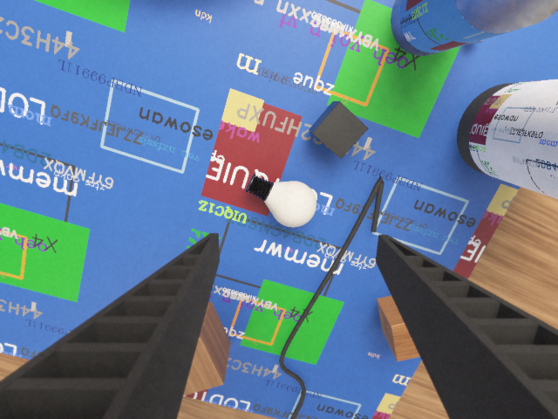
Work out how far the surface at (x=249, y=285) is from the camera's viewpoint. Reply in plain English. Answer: It's roughly 25.5cm from the lens.
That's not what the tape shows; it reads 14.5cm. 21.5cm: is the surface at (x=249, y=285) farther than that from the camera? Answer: No.
